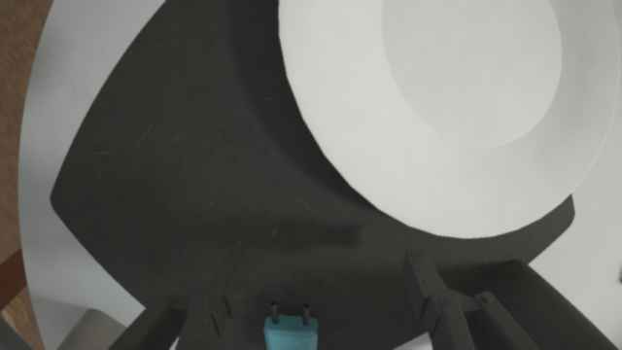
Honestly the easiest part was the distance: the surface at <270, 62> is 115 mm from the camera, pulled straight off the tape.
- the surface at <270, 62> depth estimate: 115 mm
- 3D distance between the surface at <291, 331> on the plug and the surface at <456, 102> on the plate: 154 mm
